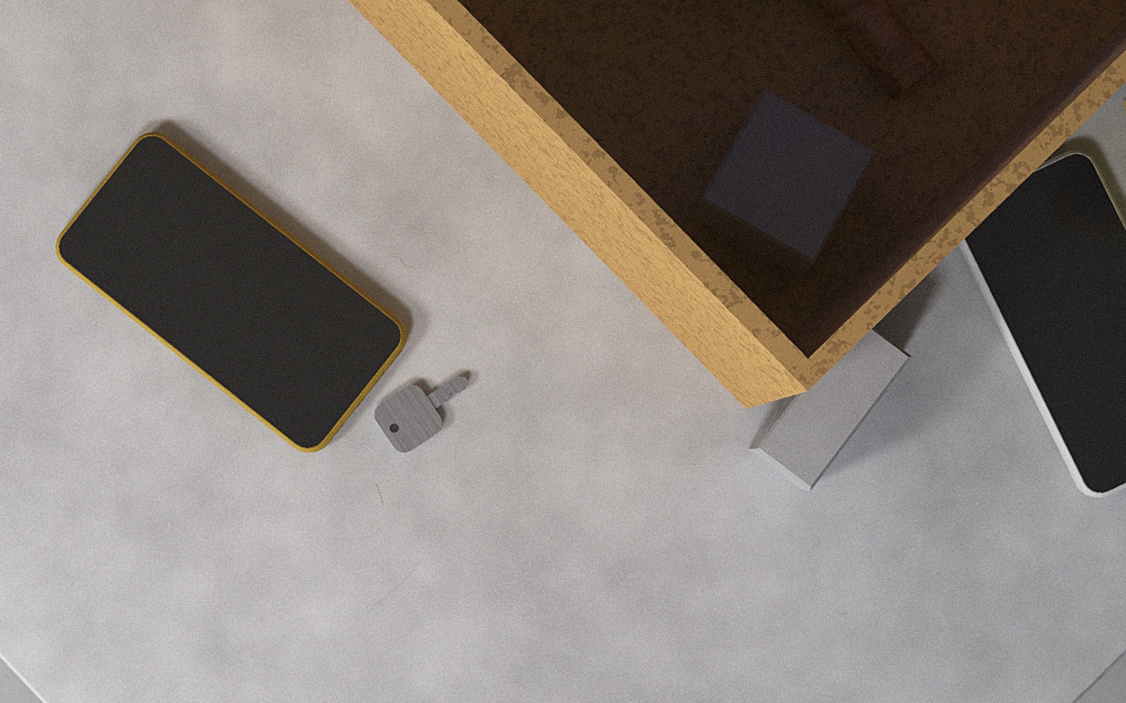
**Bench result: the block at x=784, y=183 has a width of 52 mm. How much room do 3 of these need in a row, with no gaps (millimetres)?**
156 mm.

